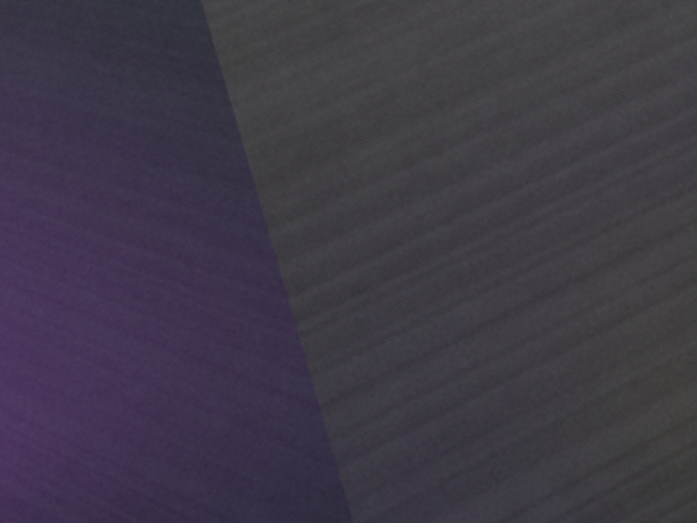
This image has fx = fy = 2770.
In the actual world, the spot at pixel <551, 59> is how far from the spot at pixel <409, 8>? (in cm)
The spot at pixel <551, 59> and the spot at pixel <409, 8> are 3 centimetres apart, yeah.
I get 3cm.

